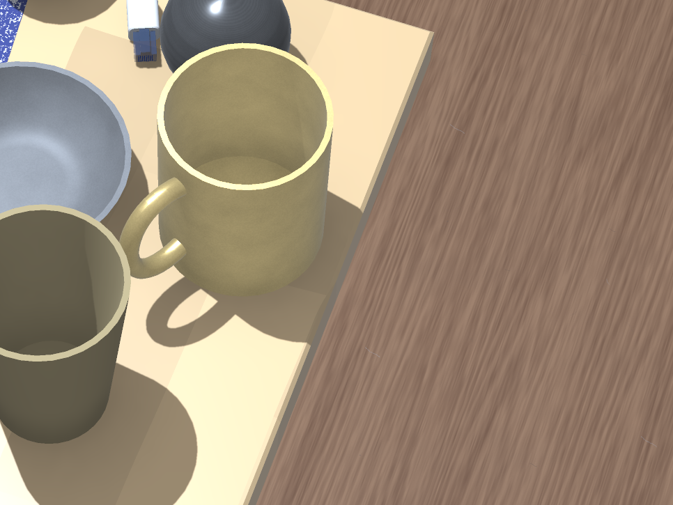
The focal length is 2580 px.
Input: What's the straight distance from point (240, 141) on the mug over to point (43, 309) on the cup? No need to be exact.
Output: 14 cm.
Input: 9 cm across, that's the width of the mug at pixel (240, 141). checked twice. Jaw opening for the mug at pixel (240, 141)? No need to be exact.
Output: 9 cm.
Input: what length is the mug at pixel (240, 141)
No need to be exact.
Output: 14 cm.
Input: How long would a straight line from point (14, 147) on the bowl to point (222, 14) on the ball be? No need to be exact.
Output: 14 cm.
